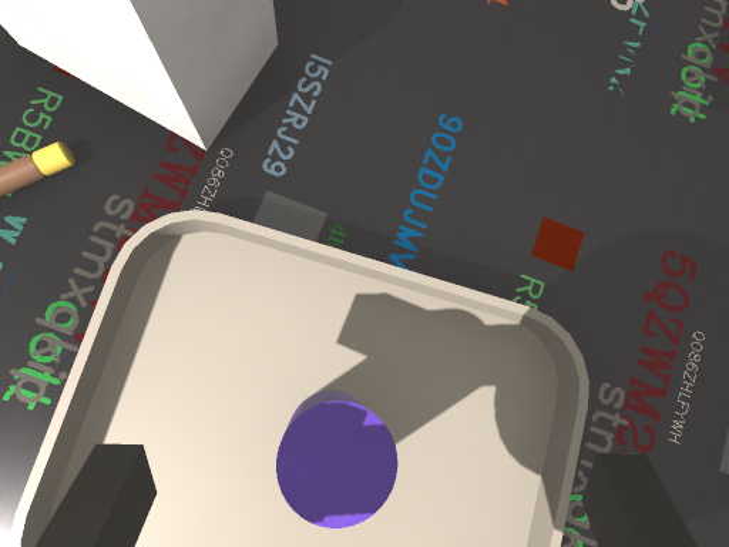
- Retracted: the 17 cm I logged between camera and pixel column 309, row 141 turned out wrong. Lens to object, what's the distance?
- 23 cm
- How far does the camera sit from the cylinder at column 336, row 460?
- 15 cm
